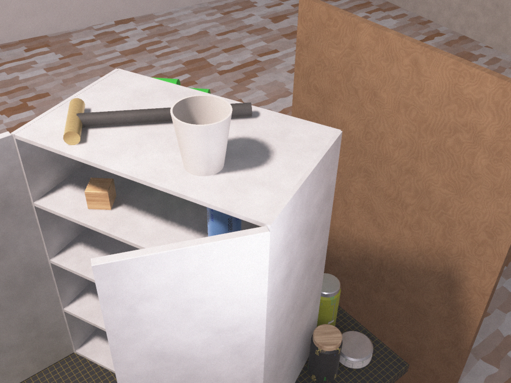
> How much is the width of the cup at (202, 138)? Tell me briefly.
I'd put it at 77 millimeters.
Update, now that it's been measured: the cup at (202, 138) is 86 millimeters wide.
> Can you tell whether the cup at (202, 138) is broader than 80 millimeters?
yes
